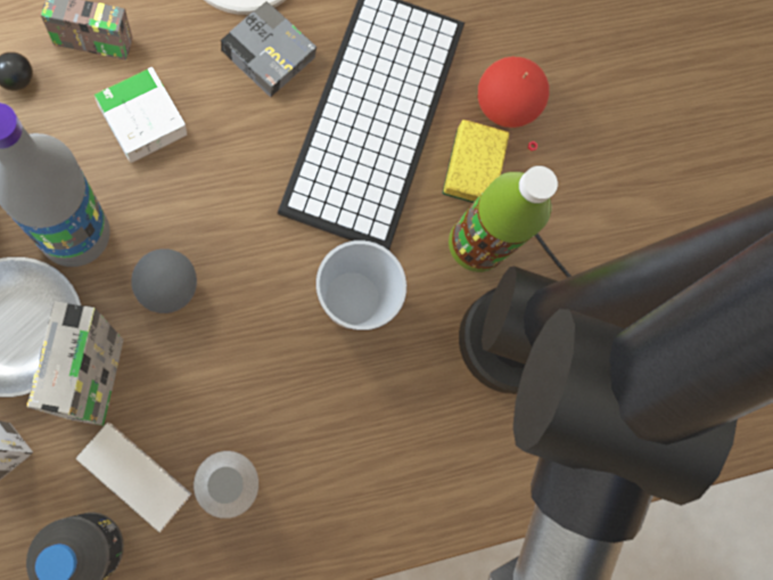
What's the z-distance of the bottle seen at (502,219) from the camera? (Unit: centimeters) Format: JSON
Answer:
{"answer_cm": 78.8}
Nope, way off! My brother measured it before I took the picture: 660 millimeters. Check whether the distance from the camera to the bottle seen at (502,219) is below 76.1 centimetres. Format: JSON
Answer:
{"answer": true}
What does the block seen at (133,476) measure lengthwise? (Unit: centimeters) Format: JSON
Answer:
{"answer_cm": 9.1}
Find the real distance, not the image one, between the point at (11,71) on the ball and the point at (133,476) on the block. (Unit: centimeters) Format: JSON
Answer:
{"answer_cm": 37.5}
